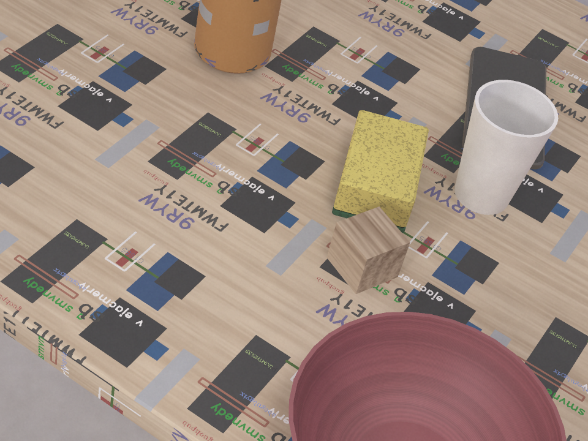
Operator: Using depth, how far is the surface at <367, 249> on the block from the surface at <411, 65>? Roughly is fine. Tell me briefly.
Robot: Somewhere around 29 centimetres.
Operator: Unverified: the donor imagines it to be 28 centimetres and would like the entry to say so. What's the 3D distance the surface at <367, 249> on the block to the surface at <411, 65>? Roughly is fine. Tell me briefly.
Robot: Straight line: 29 centimetres.
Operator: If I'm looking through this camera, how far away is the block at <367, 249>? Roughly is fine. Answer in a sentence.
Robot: The camera is 88 centimetres from the block at <367, 249>.
